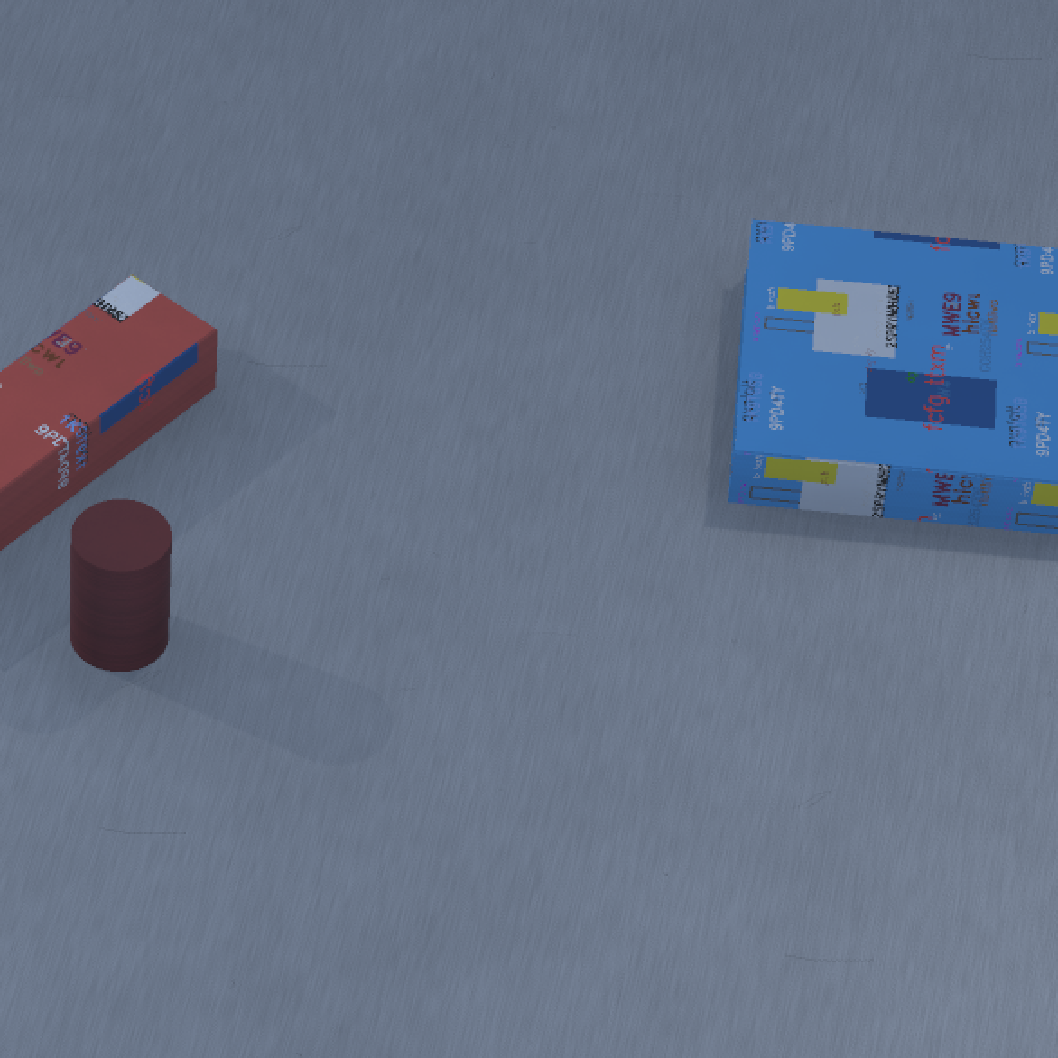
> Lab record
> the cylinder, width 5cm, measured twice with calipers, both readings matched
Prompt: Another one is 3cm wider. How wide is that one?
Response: 8cm

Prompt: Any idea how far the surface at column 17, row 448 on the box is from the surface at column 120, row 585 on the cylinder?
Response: roughly 13cm

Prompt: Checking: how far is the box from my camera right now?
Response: roughly 297cm

